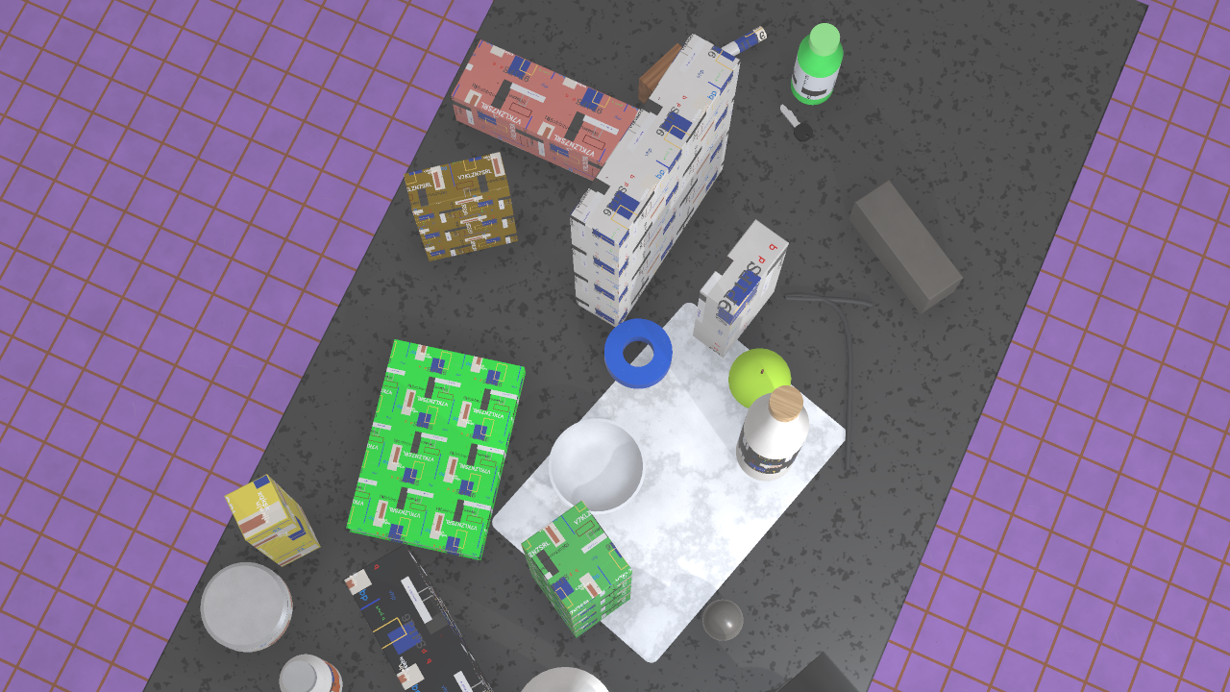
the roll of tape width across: 0.07m
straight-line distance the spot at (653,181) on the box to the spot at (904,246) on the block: 0.35m
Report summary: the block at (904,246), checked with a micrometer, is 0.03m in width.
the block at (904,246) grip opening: 0.03m
